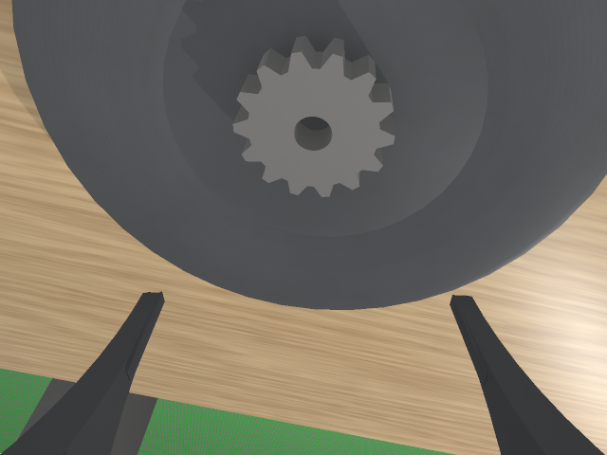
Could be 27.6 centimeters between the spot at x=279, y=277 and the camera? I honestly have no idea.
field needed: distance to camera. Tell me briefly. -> The camera is 21.8 centimeters from the spot at x=279, y=277.
